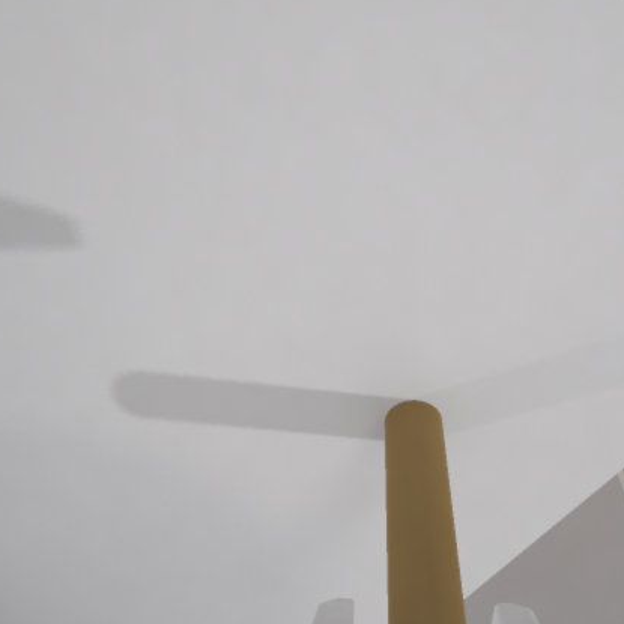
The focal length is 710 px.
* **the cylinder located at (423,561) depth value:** 16.9 cm
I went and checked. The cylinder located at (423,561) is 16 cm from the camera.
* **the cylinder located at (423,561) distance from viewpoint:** 16 cm
